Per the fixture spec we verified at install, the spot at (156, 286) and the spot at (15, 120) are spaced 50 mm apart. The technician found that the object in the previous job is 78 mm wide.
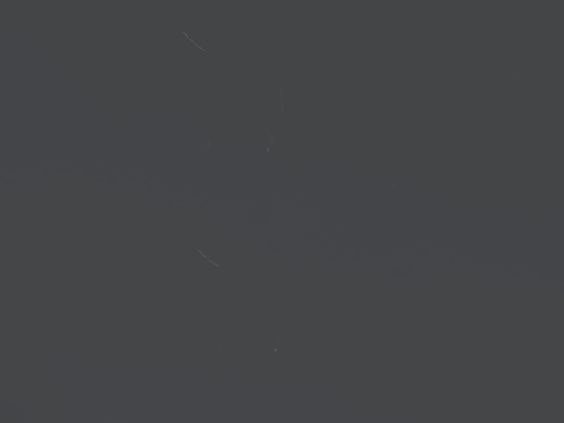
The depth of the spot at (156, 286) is 669 mm.
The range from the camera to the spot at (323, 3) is 587 mm.
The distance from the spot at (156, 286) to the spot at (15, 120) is 50 mm.
